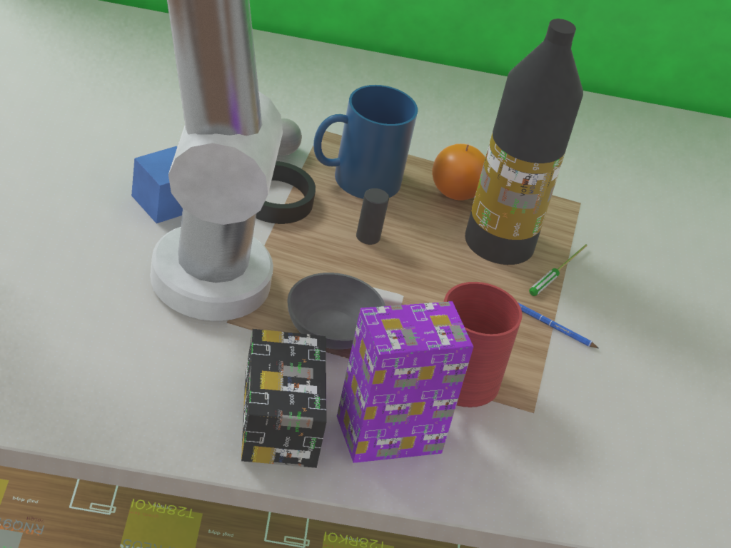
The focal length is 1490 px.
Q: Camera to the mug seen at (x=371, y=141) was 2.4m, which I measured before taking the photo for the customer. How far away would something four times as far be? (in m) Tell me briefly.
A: It works out to 9.6m.
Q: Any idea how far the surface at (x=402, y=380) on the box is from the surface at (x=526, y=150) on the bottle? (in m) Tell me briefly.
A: It comes to 0.49m.
